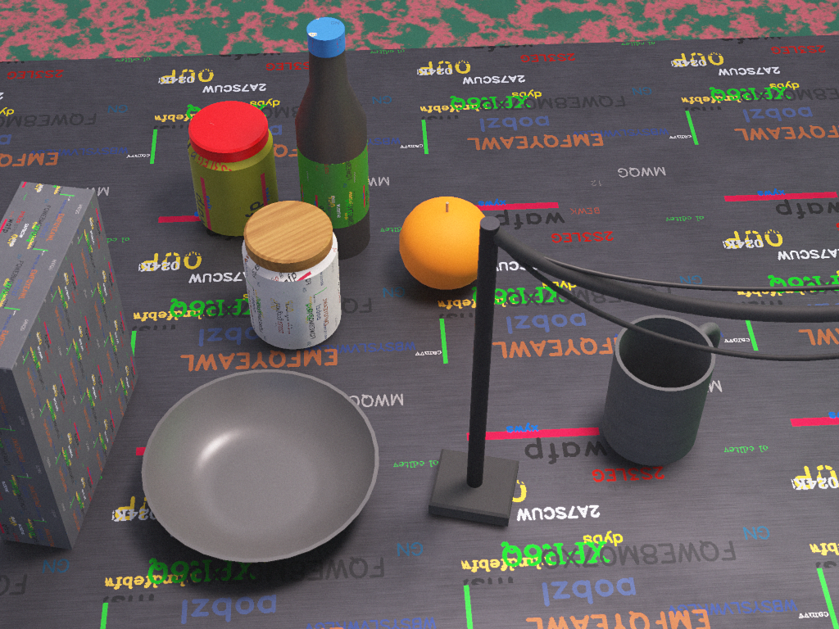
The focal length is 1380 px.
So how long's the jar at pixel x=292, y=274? The overall length of the jar at pixel x=292, y=274 works out to 12.5 cm.
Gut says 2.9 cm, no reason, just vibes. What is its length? The span of the jar at pixel x=292, y=274 along its longest direction is 12.5 cm.
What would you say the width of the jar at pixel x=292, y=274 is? The true width of the jar at pixel x=292, y=274 is 7.5 cm.
